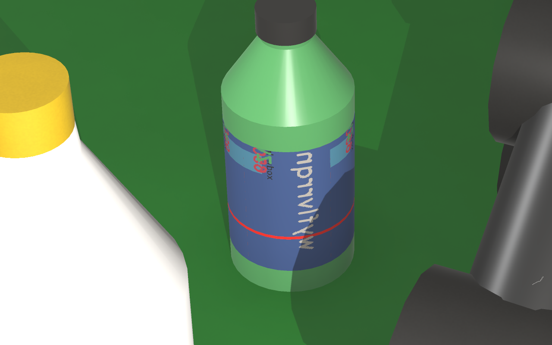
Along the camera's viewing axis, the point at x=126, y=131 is 94.7 cm out.
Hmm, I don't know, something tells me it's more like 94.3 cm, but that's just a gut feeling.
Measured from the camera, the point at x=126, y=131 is 94.7 cm away.
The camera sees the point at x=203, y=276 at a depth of 84.4 cm.
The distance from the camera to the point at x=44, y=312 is 45.9 cm.
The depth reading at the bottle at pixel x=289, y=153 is 77.5 cm.
